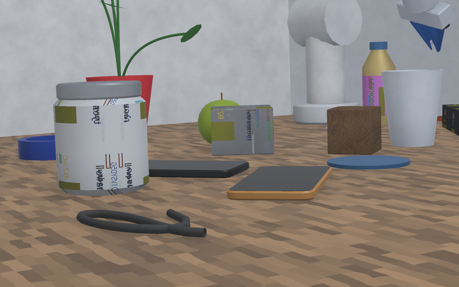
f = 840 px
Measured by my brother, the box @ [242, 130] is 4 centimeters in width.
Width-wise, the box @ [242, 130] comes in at 4 centimeters.
